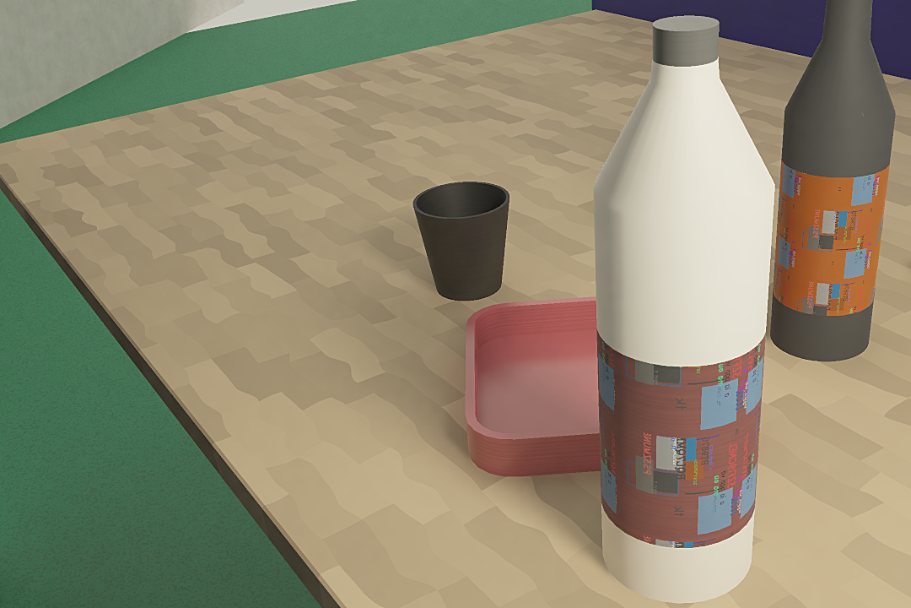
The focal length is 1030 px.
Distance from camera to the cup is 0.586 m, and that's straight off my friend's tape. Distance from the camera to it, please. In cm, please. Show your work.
Distance = 58.6 cm (as stated)
There's nothing to calculate: the depth is 58.6 cm.
